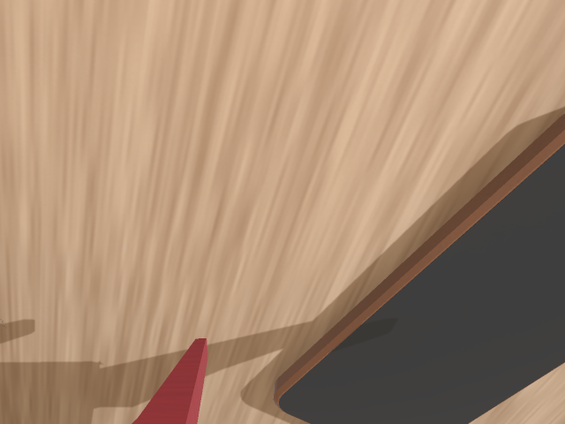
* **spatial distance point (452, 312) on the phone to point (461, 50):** 7.8 cm.
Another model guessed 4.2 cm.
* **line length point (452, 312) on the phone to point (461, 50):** 7.8 cm.
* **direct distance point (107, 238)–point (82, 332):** 4.5 cm.
